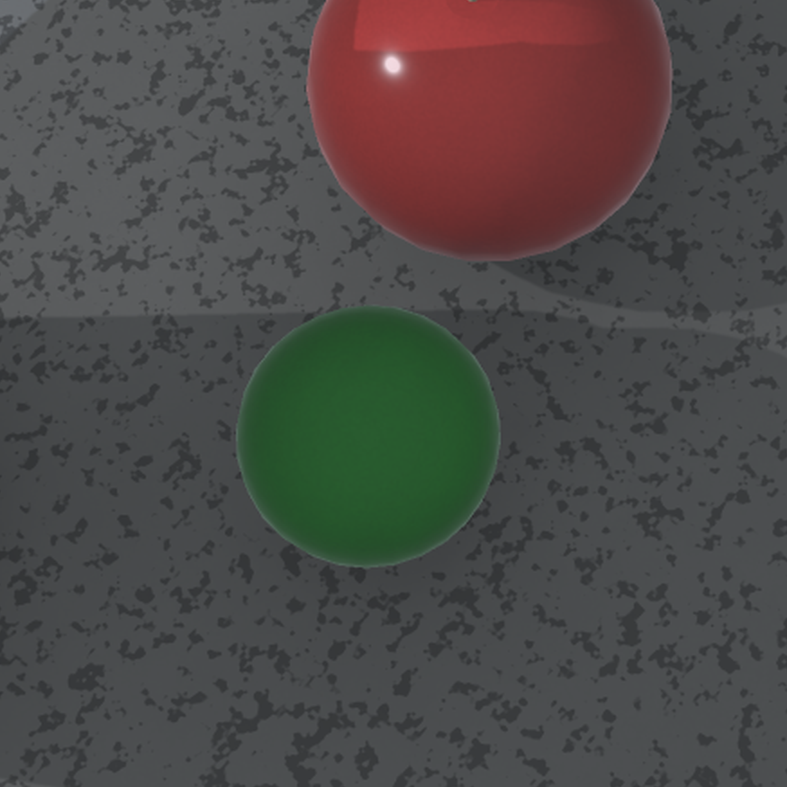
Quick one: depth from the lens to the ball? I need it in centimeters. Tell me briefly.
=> 53.9cm or so.
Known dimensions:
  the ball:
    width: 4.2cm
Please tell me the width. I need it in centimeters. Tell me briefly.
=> 4.2cm
